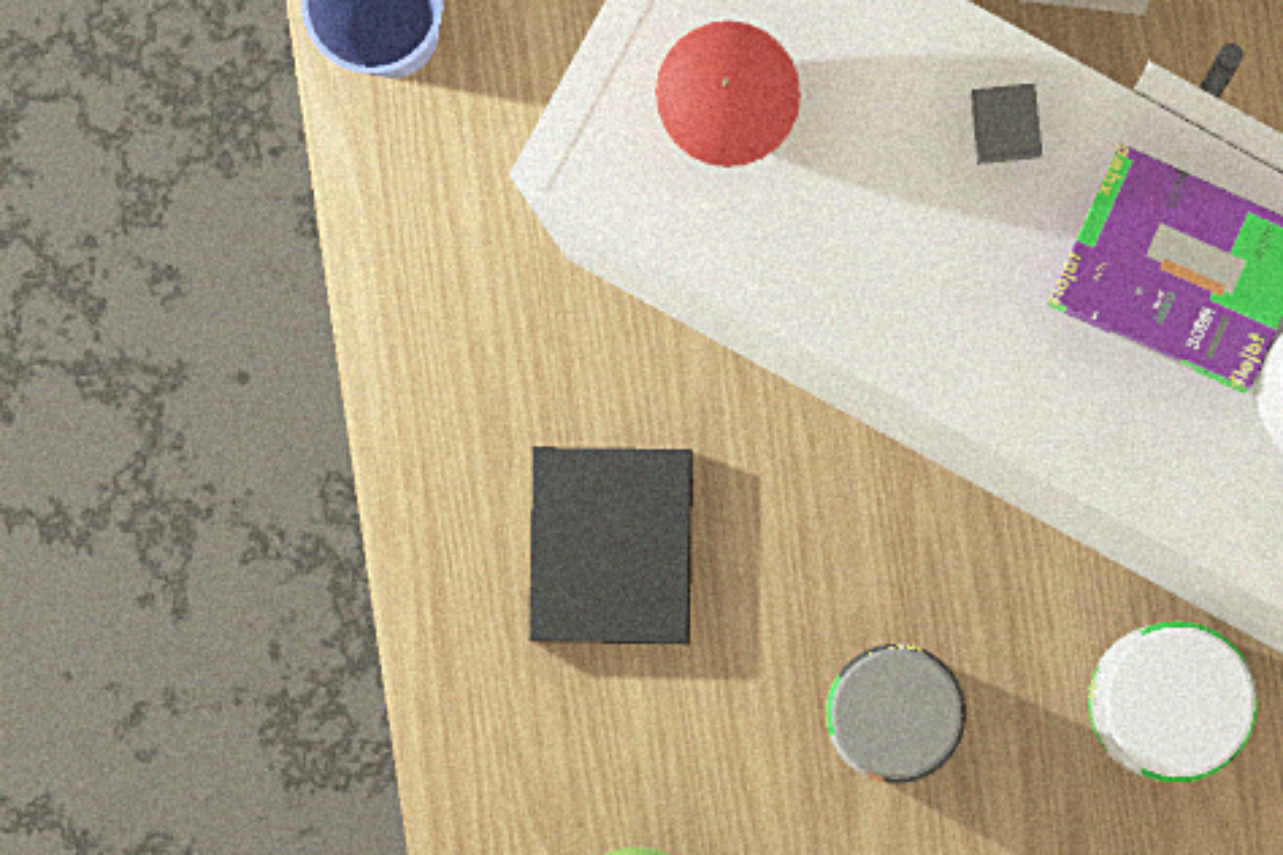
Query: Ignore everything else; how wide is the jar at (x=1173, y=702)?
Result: About 0.08 metres
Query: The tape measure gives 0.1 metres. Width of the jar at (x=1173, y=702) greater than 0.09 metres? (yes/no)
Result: Yes
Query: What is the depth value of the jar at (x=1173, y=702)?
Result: About 2.47 metres
